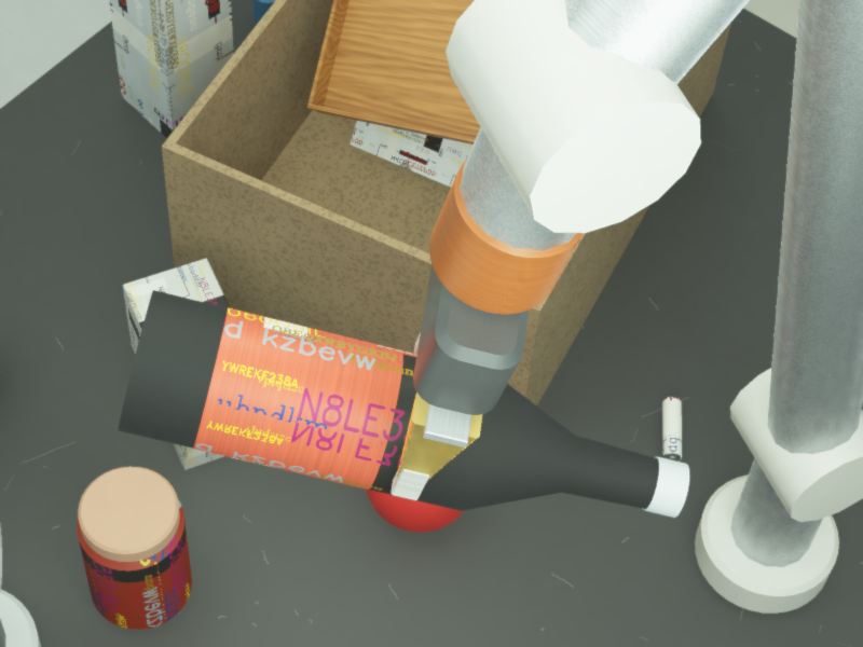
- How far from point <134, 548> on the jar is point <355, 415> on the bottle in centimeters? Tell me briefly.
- Somewhere around 31.8 centimetres.
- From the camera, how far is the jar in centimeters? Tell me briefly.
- About 121 centimetres from the camera.
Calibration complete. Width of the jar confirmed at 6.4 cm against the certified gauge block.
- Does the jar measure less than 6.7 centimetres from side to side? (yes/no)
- yes
